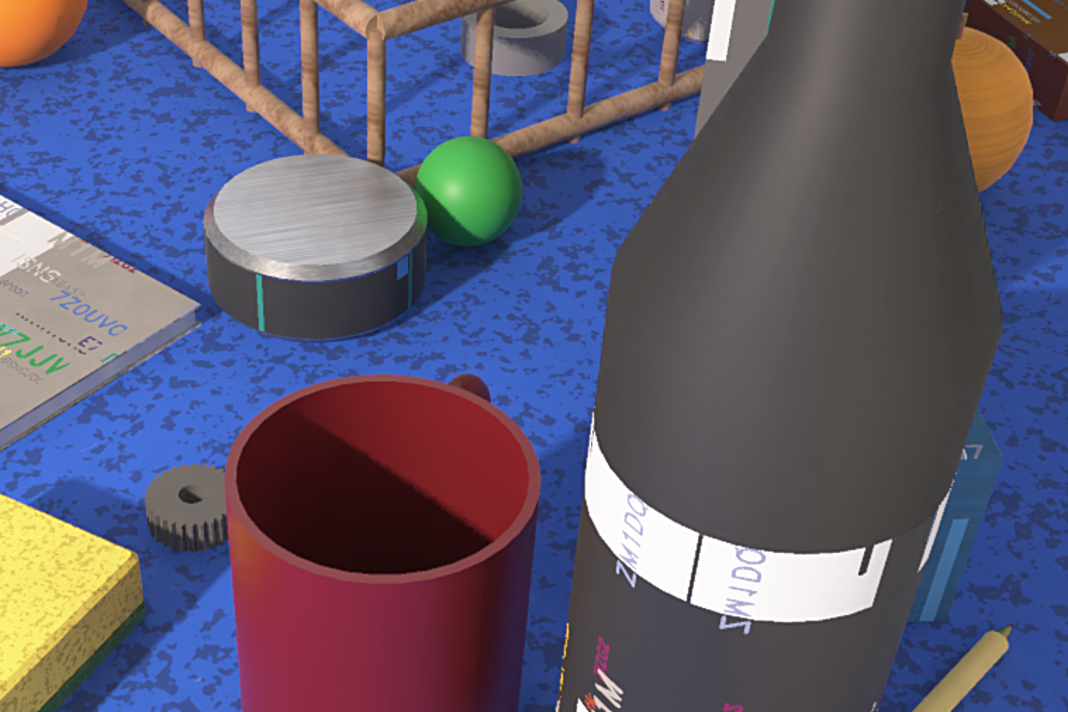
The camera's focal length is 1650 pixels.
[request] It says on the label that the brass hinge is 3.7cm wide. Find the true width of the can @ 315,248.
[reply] 8.2cm.
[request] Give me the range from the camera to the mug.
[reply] 41.9cm.
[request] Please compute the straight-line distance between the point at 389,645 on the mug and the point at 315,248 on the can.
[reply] 23.2cm.
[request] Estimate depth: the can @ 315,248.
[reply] 60.6cm.
